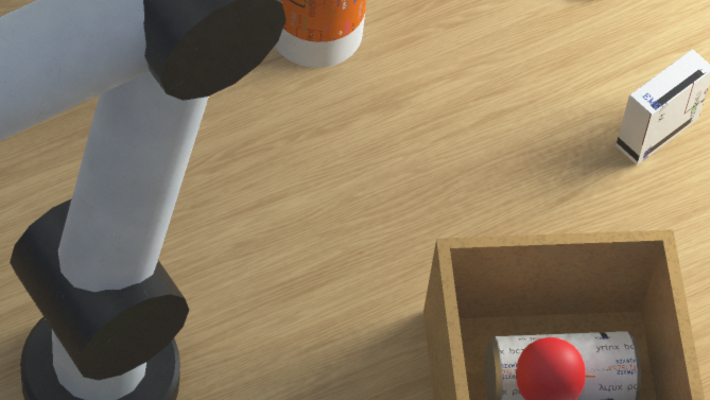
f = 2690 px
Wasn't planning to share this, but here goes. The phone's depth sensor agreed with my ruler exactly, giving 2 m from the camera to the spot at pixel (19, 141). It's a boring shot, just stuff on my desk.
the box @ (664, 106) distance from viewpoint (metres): 2
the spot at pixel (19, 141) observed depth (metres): 2
